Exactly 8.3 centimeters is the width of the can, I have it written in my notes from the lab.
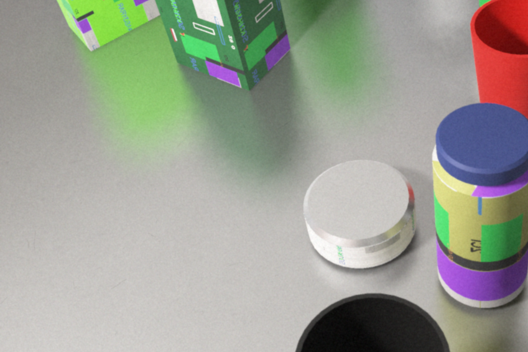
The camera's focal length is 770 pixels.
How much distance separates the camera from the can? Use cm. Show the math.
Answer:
Actual size = 8.3 cm (given)
Endpoints: (304, 214), (415, 214)
Apparent size = 415 - 304 = 111 px
Depth = focal length × actual size / apparent size = 770 × 8.3 / 111 = 57.6 cm
